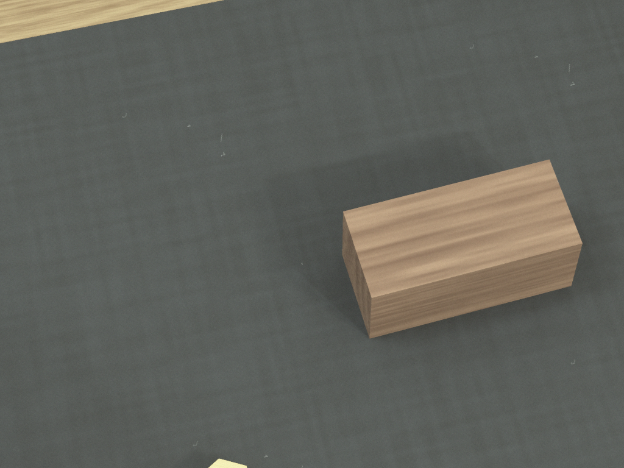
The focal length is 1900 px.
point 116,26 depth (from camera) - 838 mm
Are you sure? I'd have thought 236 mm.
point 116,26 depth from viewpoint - 838 mm
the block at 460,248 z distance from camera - 744 mm
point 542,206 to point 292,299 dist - 108 mm
